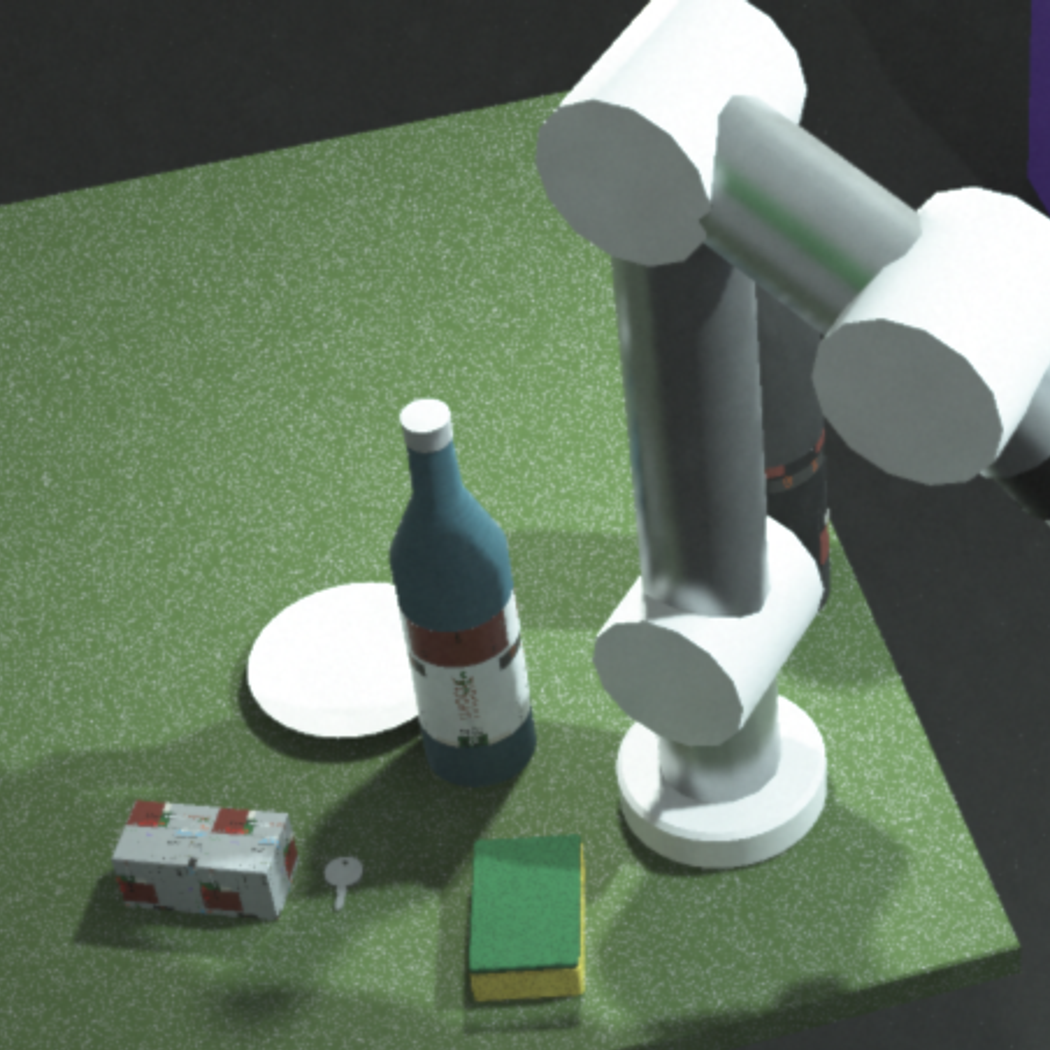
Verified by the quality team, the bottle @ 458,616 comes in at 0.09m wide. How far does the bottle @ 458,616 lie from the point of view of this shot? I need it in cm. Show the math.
Real size ≈ 9.0 cm (from the question)
Opposite edges: (399, 603), (511, 582)
Size in the image = √((511 - 399)² + (603 - 582)²) = 114 px
Focal length ≈ 2950 px
Depth = focal length · real size / size in the image = 2950 · 9.0 / 114 = 232.9 cm
